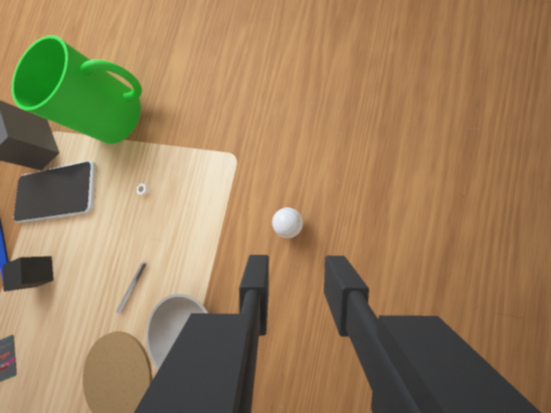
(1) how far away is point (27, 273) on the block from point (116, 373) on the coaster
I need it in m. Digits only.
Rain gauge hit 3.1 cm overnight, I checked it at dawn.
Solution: 0.174
